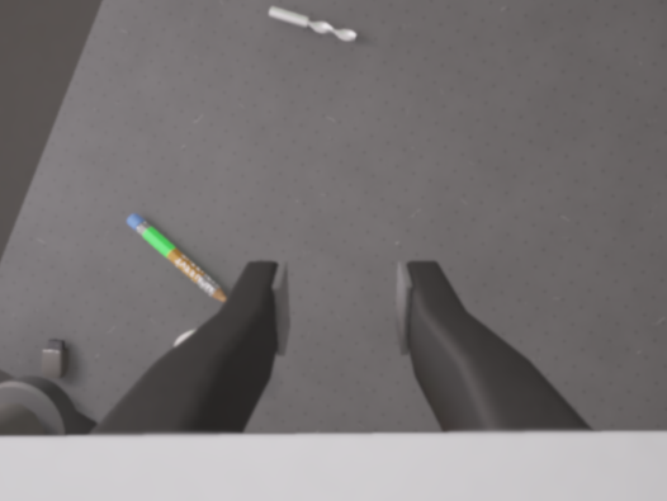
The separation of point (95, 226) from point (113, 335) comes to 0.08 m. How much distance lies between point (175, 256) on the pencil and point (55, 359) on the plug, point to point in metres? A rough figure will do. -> 0.12 m
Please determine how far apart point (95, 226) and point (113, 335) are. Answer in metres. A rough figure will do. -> 0.08 m
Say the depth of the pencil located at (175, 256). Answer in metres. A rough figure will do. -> 0.32 m
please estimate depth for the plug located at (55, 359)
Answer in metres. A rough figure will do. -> 0.34 m
